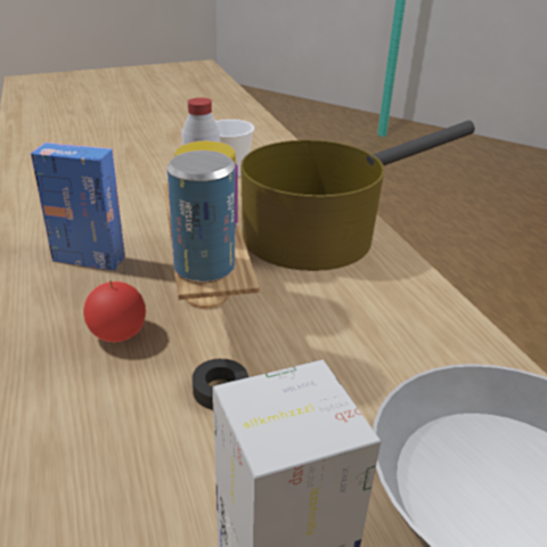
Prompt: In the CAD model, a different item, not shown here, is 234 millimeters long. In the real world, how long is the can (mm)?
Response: 132 millimeters

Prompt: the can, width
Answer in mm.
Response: 63 millimeters

